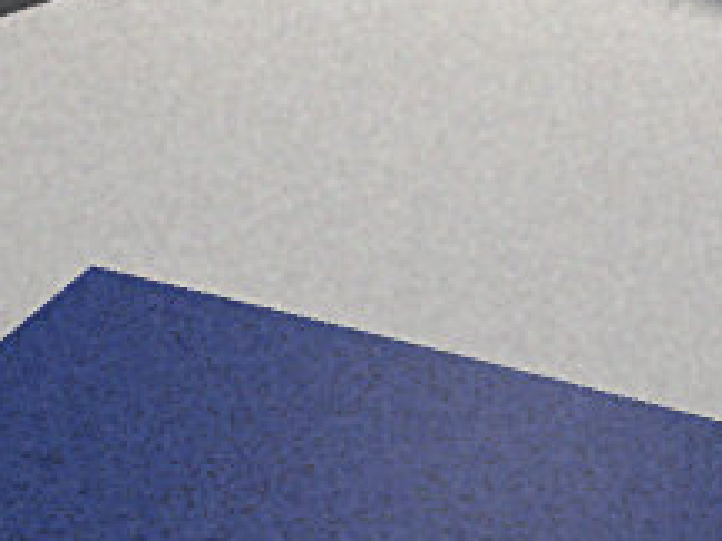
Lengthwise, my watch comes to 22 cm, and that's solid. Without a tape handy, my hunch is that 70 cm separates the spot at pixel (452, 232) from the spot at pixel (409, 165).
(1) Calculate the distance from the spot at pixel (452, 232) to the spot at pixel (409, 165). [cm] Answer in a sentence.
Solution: Going straight from the spot at pixel (452, 232) to the spot at pixel (409, 165) covers 6.4 cm.
